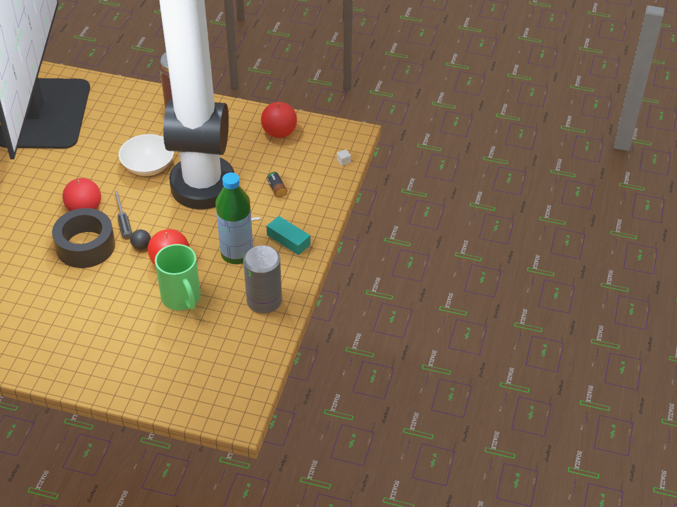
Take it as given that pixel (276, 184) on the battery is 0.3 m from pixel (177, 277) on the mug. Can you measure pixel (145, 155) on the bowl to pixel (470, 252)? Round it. 1.1 m
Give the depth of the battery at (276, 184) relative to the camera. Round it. 2 m
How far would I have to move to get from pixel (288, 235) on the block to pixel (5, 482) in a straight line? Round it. 1 m
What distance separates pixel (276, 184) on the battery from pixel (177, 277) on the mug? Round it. 0.3 m
